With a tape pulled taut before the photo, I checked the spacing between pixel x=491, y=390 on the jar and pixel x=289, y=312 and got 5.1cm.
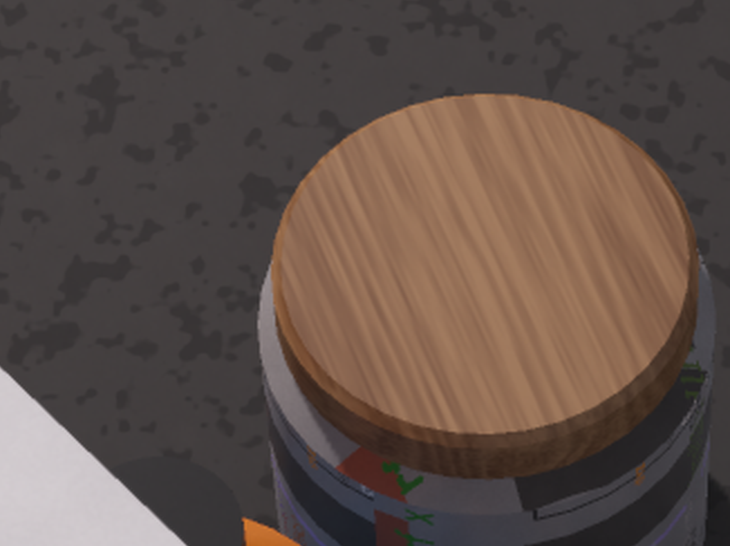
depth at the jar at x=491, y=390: 99.9cm
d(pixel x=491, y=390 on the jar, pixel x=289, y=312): 5.1cm
